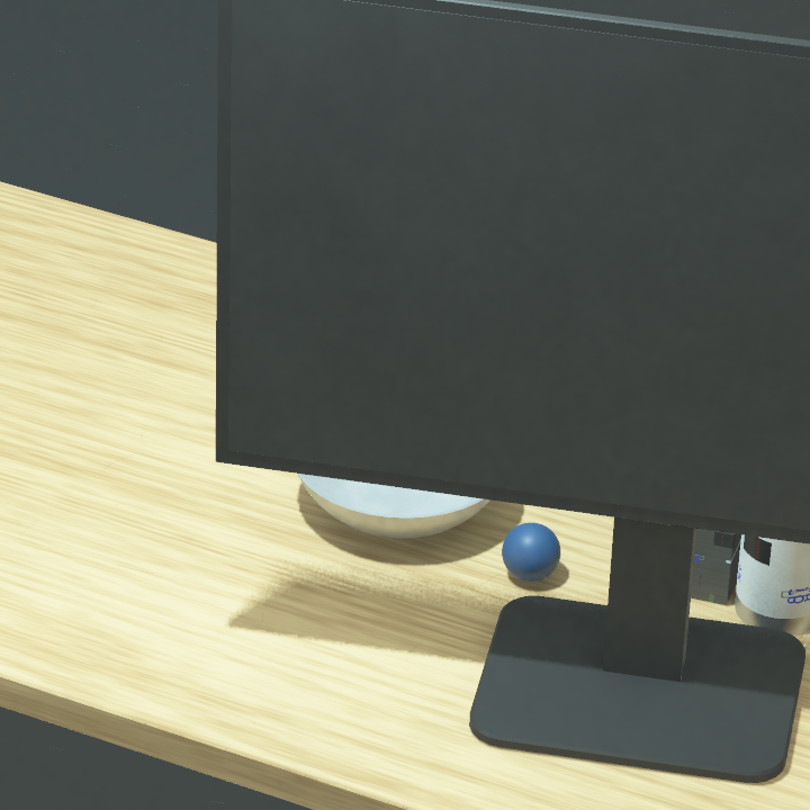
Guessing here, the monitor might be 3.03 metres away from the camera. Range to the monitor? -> 2.55 metres
